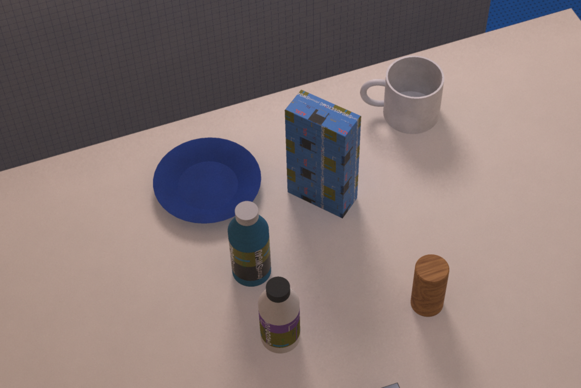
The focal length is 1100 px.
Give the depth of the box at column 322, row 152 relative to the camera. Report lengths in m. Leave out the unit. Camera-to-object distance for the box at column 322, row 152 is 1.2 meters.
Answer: 1.2
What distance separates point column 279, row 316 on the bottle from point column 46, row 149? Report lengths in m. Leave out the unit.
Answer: 0.66
